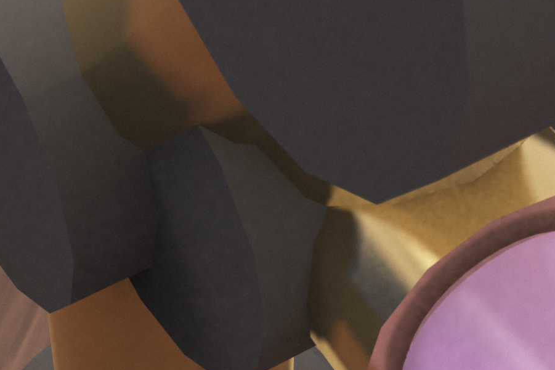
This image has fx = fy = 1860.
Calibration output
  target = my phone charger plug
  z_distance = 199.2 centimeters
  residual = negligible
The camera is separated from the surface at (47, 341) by 62.8 centimeters.
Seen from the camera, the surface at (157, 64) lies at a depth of 35.5 centimeters.
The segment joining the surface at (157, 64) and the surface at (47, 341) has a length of 28.9 centimeters.
